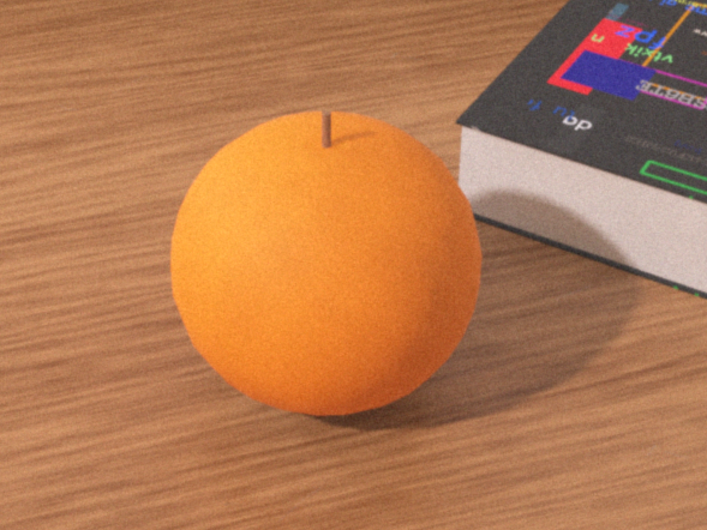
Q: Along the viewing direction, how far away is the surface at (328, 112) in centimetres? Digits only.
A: 42.4
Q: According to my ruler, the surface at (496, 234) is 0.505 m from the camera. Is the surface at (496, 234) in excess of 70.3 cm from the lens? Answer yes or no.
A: no
